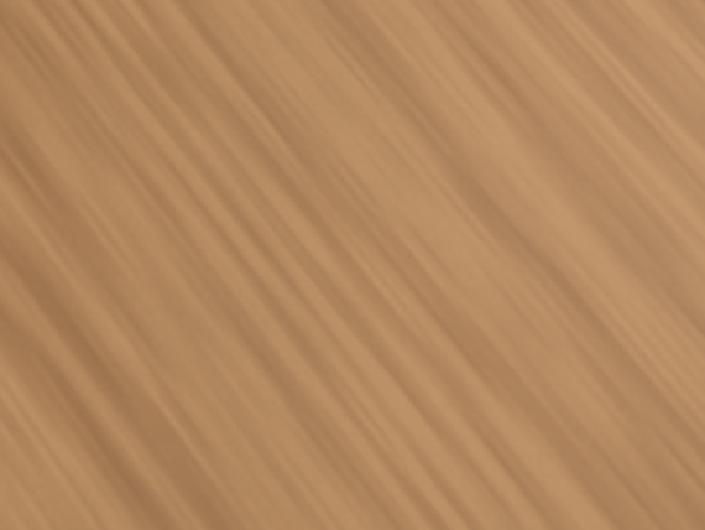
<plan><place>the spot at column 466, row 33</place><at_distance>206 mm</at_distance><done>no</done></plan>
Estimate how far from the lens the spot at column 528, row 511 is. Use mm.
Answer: 143 millimeters
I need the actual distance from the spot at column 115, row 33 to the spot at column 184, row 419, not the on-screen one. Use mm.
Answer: 53 millimeters
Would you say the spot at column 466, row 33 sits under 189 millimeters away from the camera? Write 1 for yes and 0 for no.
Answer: 1
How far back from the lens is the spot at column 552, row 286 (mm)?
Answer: 152 millimeters
